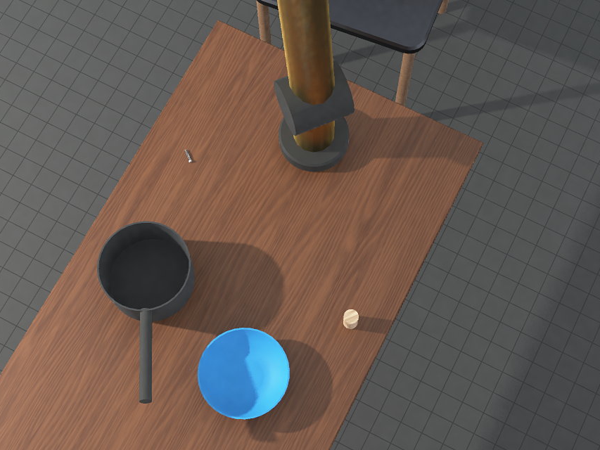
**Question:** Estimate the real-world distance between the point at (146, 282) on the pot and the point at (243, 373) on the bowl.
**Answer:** ~0.8 feet.

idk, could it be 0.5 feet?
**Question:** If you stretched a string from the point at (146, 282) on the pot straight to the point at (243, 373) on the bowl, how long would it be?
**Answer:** ~0.8 feet.

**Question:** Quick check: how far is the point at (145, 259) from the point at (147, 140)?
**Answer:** ~0.8 feet.

